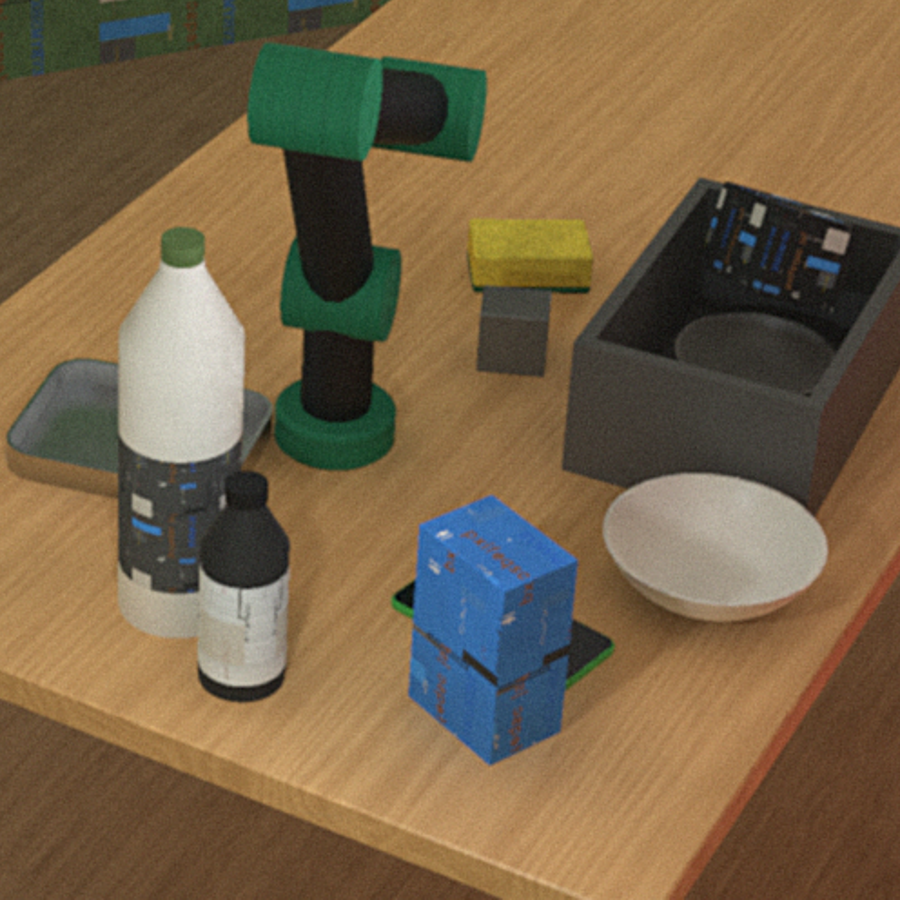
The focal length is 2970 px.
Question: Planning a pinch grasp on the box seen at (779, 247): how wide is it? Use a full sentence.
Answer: The span of the box seen at (779, 247) from edge to edge is 0.08 m.

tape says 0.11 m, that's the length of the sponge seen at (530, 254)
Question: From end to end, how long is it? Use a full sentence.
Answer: The span of the sponge seen at (530, 254) along its longest direction is 0.11 m.

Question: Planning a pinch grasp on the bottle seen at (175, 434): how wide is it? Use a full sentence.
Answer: Edge to edge, the bottle seen at (175, 434) spans 0.09 m.

